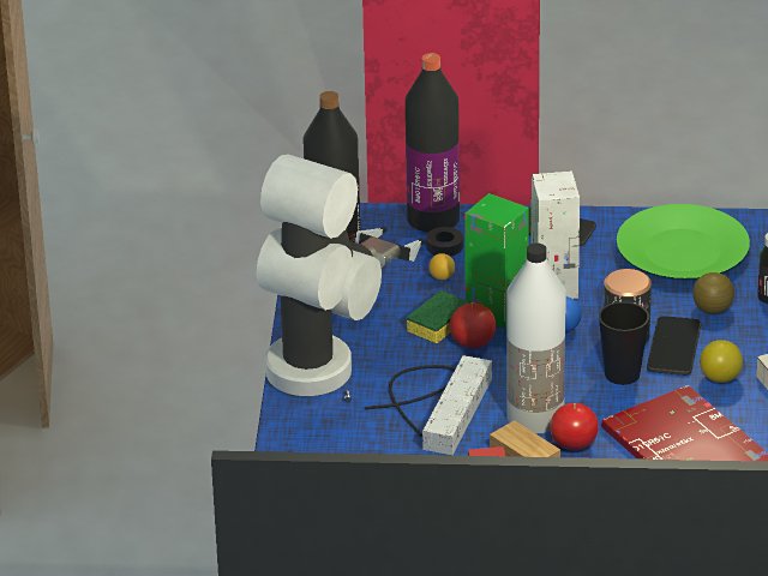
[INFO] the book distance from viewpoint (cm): 515
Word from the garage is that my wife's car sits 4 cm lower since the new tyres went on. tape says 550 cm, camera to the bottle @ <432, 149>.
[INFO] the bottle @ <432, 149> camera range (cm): 550
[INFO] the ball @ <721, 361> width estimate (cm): 6
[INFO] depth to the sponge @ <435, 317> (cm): 534
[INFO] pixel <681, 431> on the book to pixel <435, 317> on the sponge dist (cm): 47
